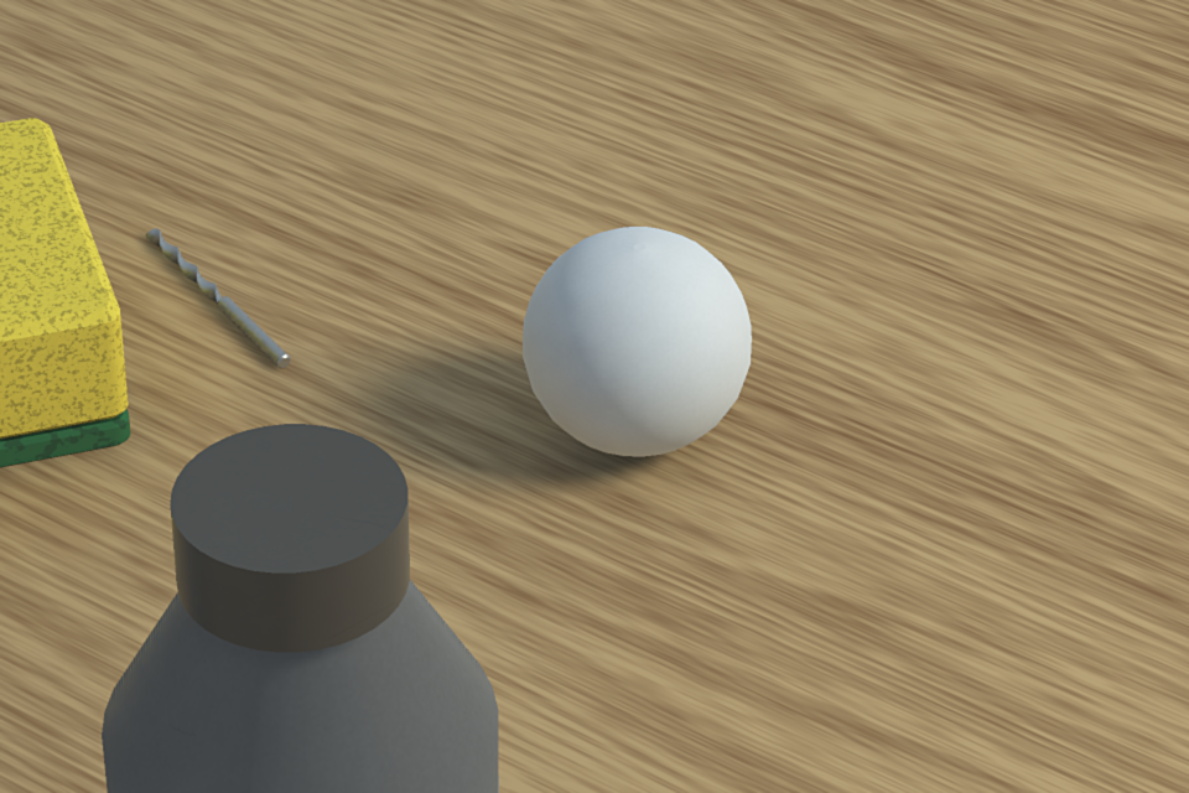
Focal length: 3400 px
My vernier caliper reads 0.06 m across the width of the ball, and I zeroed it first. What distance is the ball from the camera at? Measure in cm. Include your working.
Actual span ≈ 6.0 cm (from the question)
Endpoints: (523, 341), (751, 341)
Span in pixels = 751 − 523 = 228 px
Distance from the camera = focal length × actual span ÷ span in pixels = 3400 × 6.0 ÷ 228 = 89.5 cm
